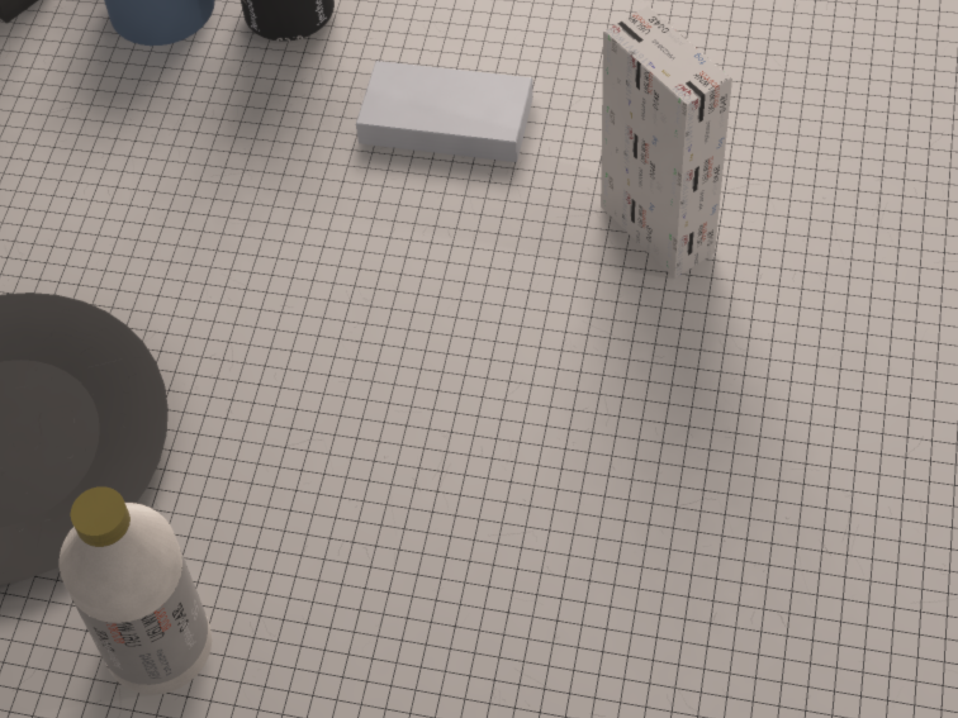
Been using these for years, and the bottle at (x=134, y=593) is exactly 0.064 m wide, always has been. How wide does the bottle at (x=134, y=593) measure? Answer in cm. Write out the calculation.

Physical size = 6.4 cm (given)
So the width is 6.4 cm.
